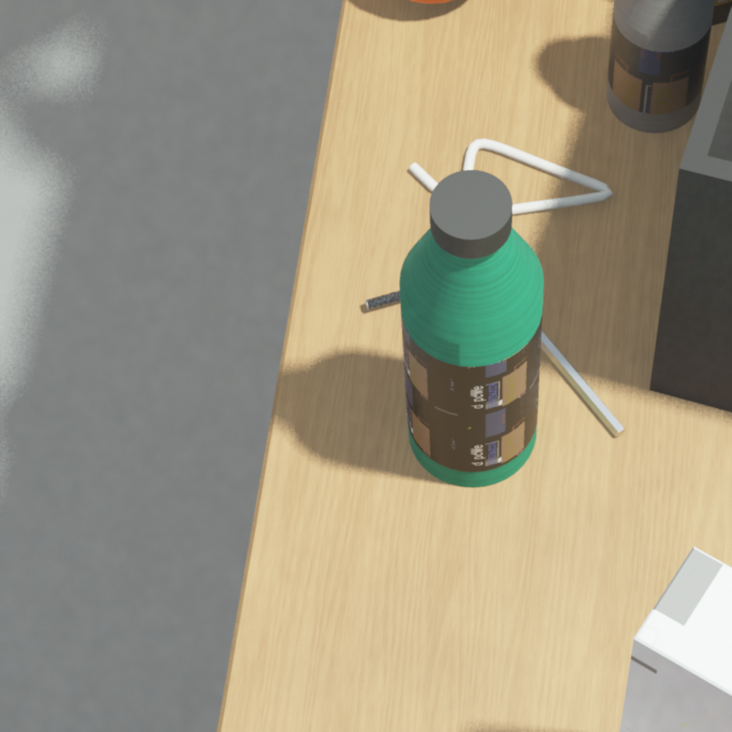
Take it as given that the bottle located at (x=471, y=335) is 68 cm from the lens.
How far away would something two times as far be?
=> 136 cm
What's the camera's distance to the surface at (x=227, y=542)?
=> 143 cm
